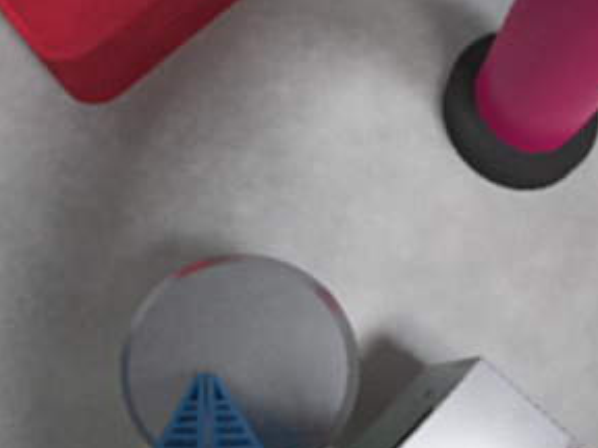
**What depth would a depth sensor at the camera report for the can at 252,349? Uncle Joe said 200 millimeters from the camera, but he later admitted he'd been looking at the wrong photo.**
175 millimeters

